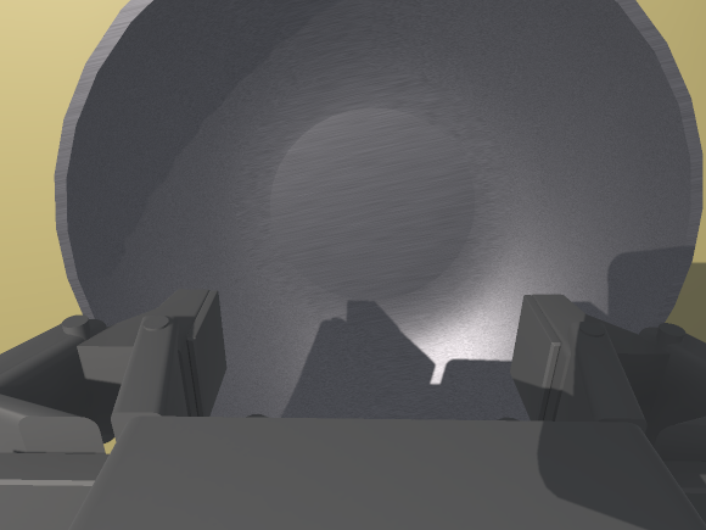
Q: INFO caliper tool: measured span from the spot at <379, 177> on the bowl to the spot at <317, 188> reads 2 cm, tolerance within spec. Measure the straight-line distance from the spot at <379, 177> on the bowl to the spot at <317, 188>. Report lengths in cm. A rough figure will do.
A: 2 cm
